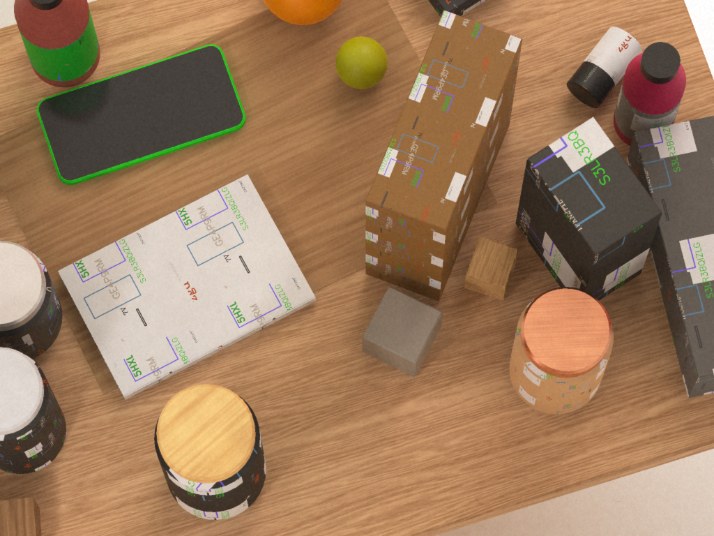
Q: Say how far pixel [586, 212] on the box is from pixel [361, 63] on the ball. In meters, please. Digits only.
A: 0.27
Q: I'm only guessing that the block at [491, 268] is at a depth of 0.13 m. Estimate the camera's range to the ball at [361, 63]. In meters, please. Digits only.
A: 2.18
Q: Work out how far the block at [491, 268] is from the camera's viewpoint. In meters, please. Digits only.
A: 2.14
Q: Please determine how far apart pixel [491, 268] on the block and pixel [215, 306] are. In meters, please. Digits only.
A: 0.22
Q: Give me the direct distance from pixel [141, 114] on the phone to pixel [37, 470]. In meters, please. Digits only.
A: 0.31
